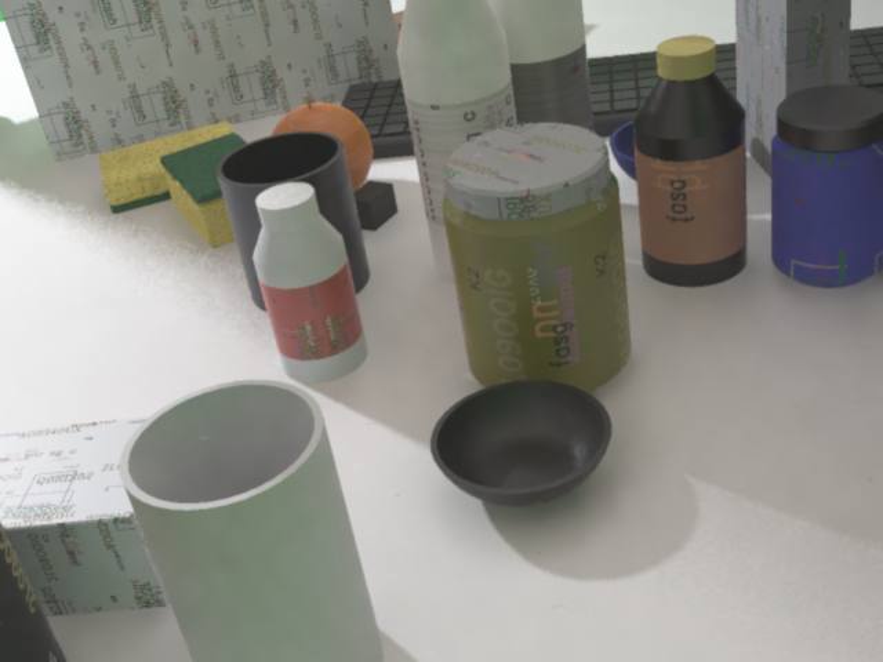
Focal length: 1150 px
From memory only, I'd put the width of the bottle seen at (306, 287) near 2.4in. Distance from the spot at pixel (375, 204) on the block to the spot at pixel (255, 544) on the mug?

16.2in

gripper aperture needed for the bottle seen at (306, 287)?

1.8in

